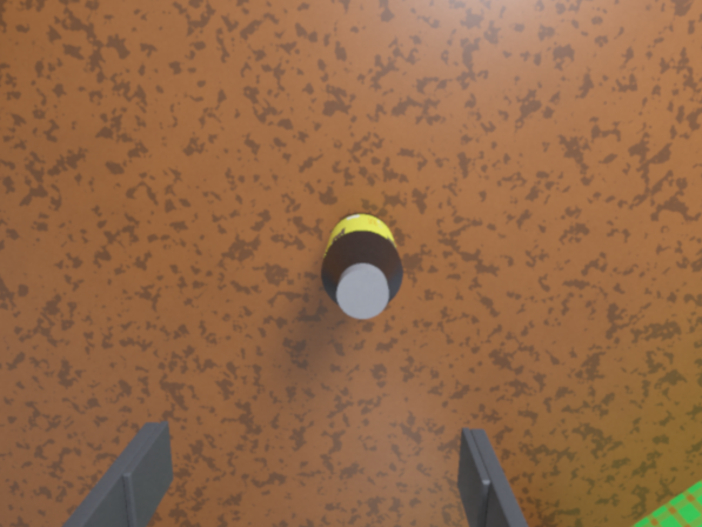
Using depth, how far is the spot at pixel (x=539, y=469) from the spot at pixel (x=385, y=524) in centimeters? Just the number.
16.9
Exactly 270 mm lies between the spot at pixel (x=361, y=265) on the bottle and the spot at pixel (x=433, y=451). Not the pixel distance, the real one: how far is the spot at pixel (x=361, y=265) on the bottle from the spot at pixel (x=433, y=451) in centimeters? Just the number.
27
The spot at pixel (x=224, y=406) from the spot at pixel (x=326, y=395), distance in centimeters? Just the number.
10
